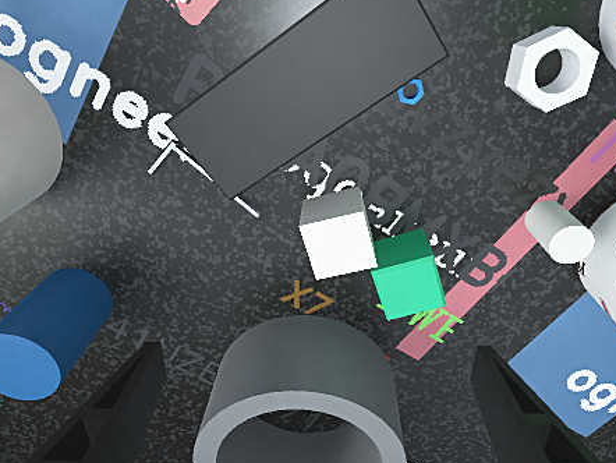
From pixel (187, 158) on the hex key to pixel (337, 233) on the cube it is 7.2 centimeters.
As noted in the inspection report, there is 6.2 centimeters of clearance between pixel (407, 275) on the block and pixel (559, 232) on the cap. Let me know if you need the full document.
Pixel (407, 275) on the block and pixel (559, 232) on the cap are 6.2 centimeters apart.
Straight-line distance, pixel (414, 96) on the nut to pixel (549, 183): 7.3 centimeters.
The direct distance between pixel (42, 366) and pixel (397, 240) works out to 15.7 centimeters.
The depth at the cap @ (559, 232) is 17 centimeters.
